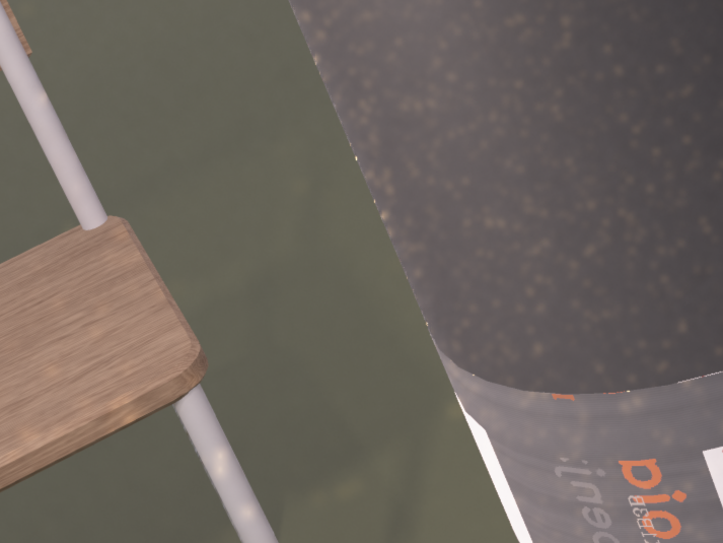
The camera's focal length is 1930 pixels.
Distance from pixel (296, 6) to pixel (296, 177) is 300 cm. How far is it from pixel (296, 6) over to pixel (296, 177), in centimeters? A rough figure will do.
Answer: 300 cm.
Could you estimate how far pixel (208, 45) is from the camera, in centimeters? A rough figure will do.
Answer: Approximately 405 cm.
